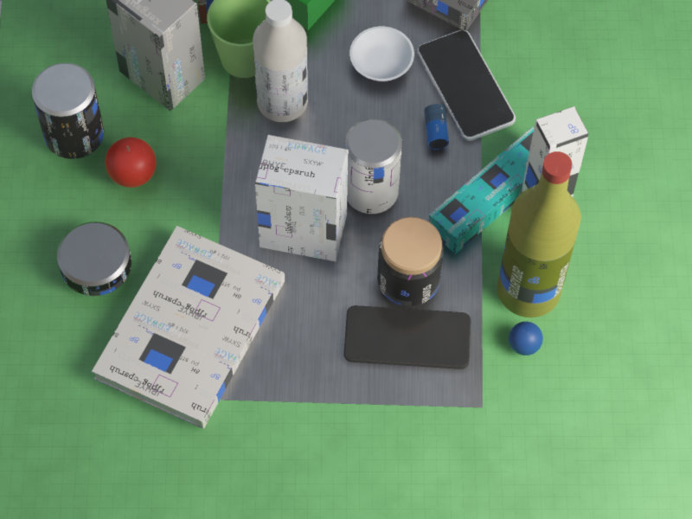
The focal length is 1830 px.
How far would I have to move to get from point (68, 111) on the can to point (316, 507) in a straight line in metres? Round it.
0.5 meters
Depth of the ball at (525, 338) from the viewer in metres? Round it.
2.1 meters
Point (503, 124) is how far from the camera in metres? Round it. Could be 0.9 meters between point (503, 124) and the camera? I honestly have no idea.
2.3 meters
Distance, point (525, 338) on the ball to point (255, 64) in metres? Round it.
0.5 meters
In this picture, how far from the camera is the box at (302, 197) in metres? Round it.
2.1 meters
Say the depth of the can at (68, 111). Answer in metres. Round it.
2.1 meters
